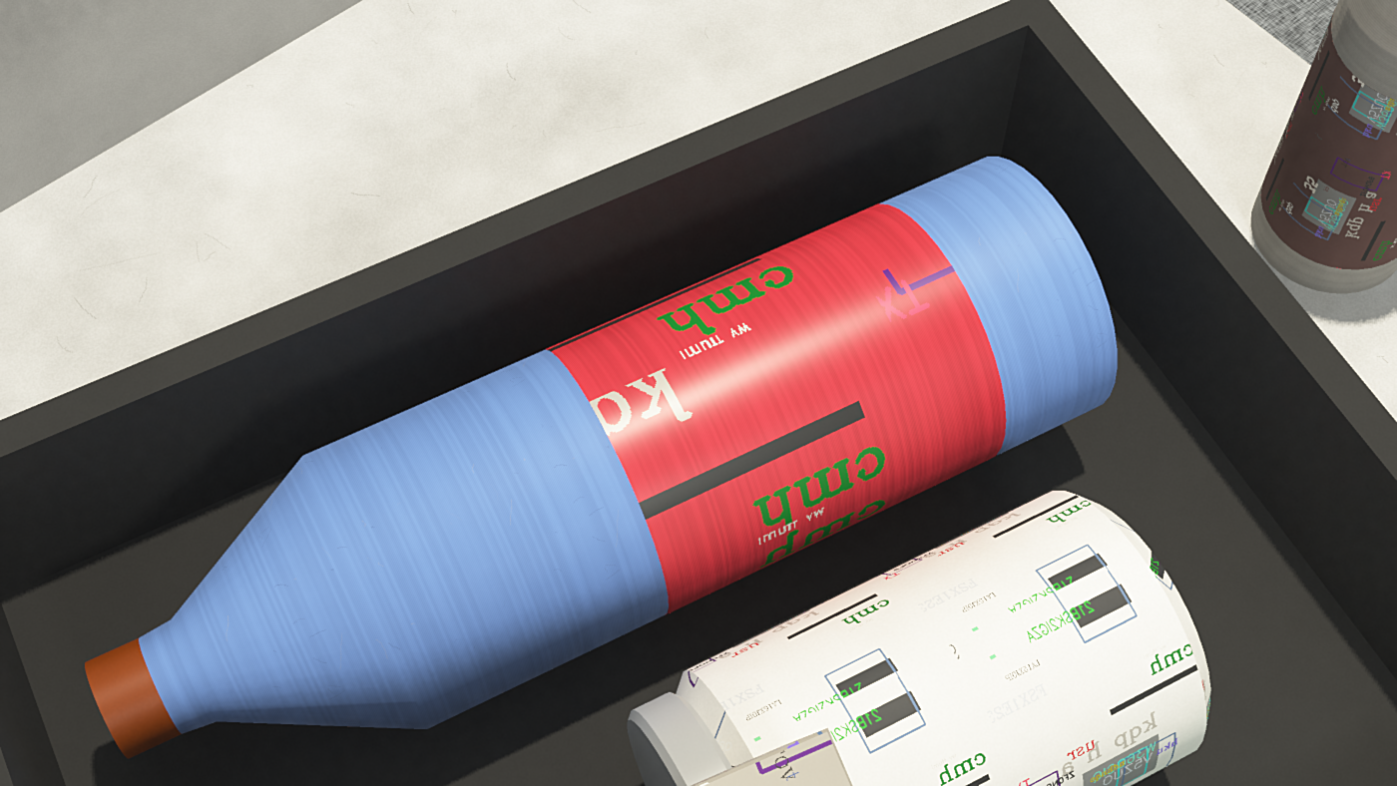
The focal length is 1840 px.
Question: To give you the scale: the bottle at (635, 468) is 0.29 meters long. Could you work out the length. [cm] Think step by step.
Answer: Actual size = 29.0 cm, as given
There's nothing to calculate: the length is 29.0 cm.
